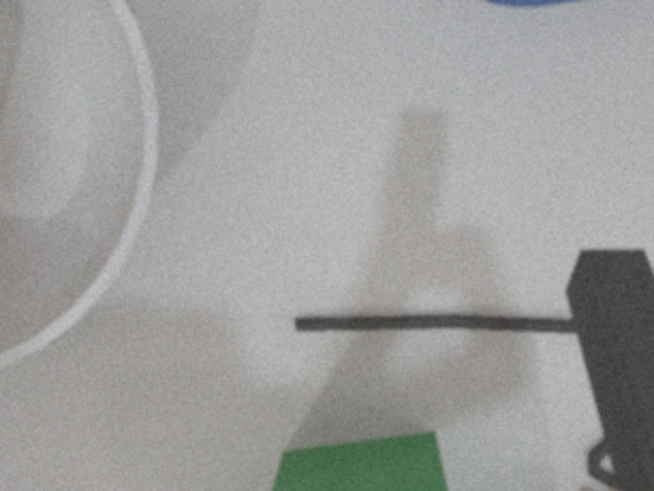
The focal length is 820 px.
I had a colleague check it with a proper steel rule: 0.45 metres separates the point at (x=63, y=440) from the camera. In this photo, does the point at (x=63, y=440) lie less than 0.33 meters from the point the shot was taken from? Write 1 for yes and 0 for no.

0

